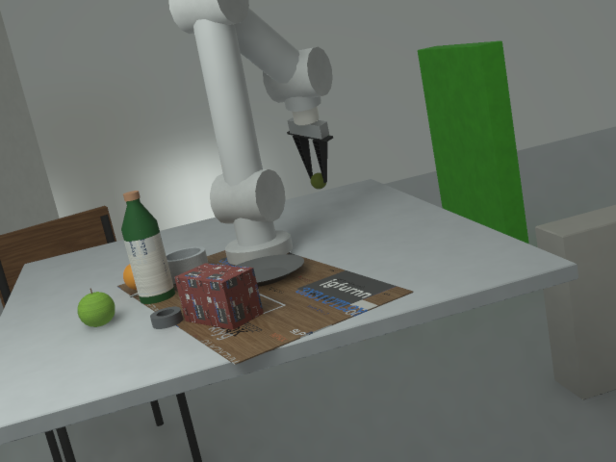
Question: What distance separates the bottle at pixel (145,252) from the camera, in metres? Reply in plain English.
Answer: Depth: 1.46 metres.

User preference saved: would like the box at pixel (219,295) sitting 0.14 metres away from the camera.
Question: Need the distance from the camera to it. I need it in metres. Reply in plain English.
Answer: It's 1.26 metres away.

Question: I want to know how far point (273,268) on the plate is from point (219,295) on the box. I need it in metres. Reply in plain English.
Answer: That's roughly 0.3 metres.

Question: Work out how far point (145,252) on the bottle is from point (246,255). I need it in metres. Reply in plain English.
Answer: Around 0.23 metres.

